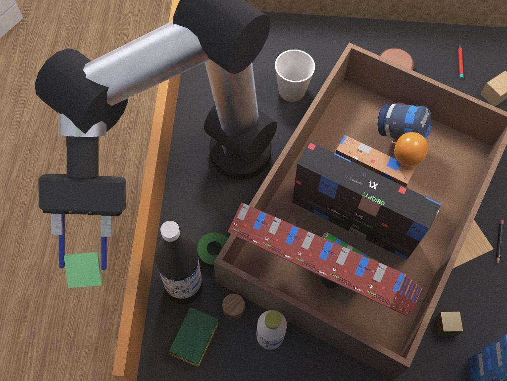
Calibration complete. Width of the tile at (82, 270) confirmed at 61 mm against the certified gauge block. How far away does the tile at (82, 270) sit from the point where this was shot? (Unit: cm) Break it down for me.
True span ≈ 6.1 cm, as given
Opposite edges: (66, 271), (100, 268)
Span in pixels = sqrt((100 - 66)^2 + (271 - 268)^2) = 34 px
Focal length ≈ 640 px
Depth = focal length * true span / span in pixels = 640 * 6.1 / 34 = 114.8 cm
